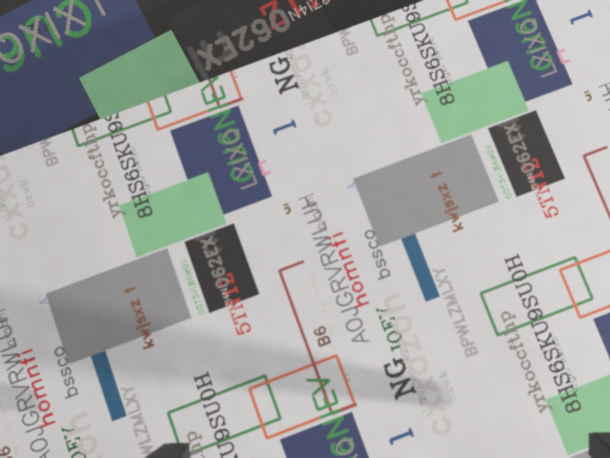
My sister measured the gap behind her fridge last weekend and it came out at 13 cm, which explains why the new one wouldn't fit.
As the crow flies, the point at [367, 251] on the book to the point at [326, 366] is 3 cm.
